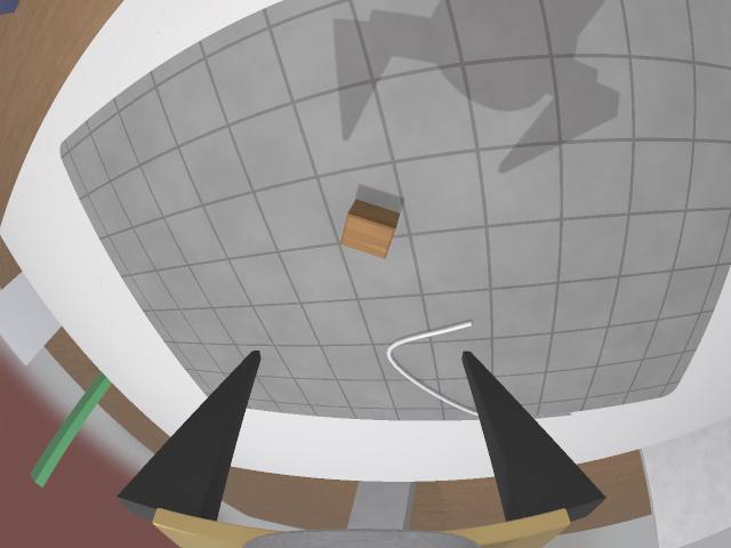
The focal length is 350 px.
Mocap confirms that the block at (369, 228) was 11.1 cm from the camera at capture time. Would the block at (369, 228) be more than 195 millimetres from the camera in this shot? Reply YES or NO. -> NO
